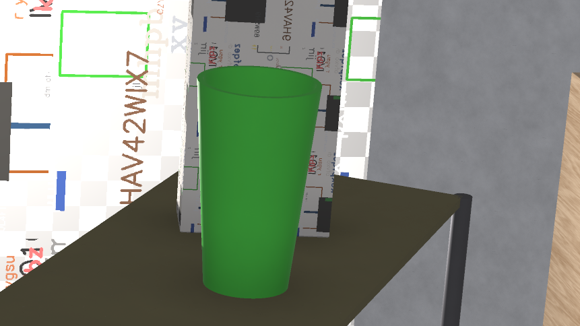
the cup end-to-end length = 12 centimetres.
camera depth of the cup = 113 centimetres.
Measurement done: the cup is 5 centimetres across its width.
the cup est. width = 5 centimetres.
